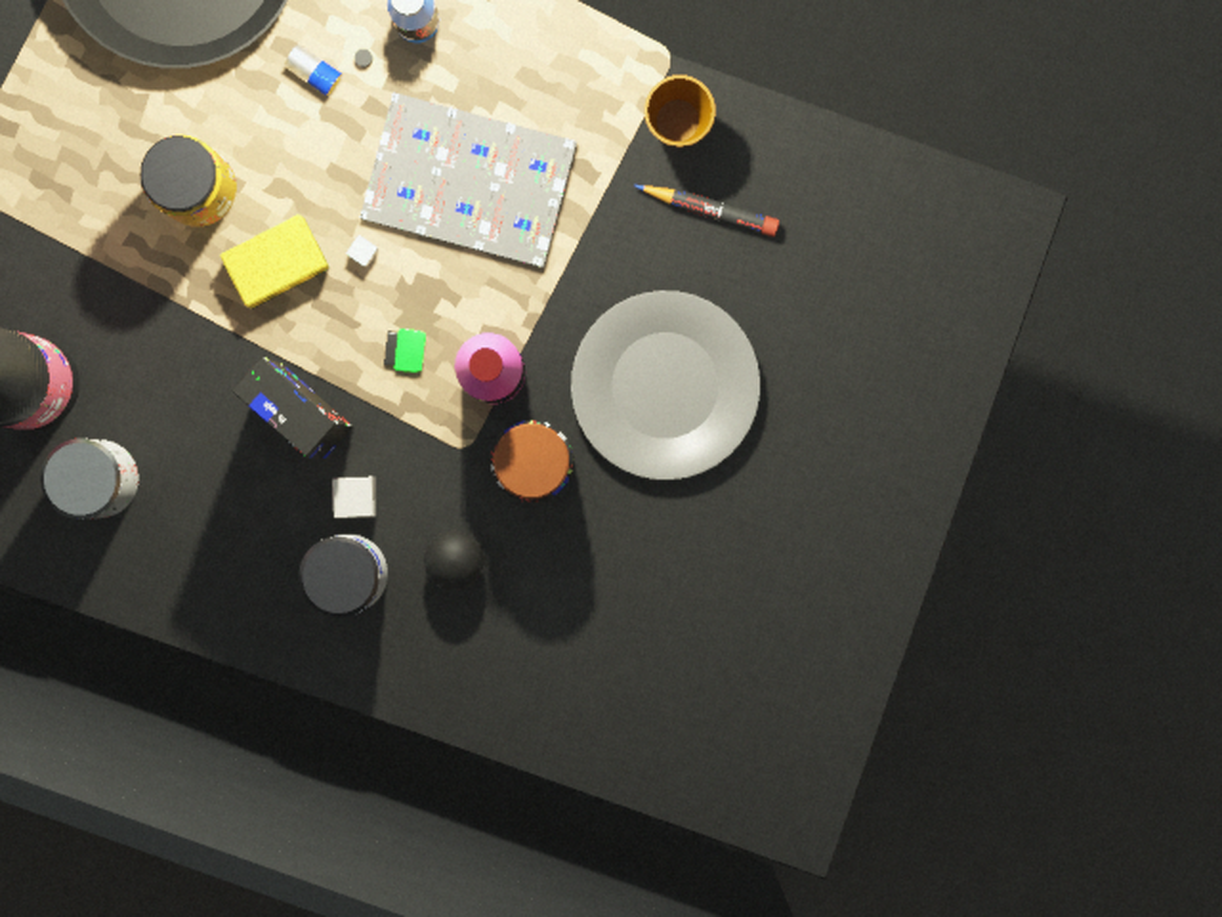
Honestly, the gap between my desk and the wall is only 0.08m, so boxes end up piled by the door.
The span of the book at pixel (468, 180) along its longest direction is 0.18m.
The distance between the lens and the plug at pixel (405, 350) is 2.87m.
